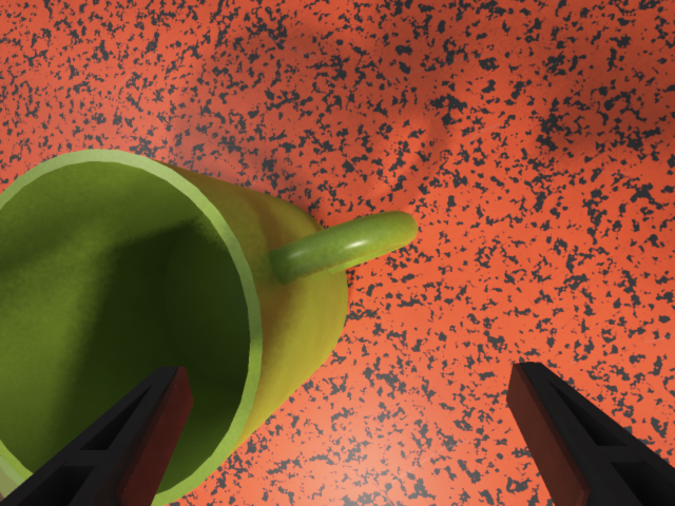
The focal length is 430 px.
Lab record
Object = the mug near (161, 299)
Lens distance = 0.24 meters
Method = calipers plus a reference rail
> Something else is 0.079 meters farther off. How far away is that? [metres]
0.319
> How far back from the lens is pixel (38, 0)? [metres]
0.267
